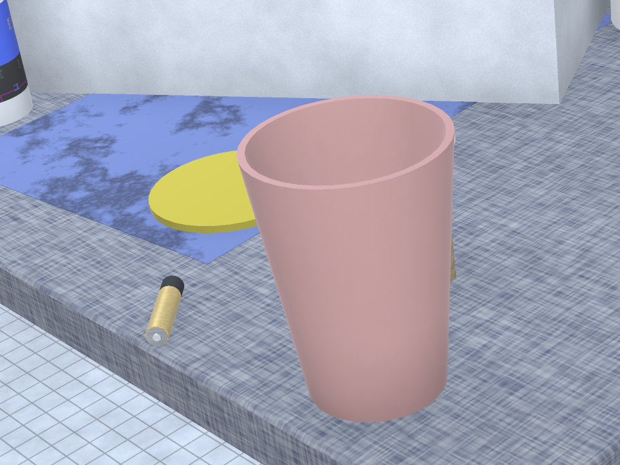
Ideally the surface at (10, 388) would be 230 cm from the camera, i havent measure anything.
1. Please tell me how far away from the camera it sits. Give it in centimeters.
209 cm
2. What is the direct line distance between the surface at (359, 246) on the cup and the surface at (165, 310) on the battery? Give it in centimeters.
15 cm
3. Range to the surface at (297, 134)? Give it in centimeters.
54 cm
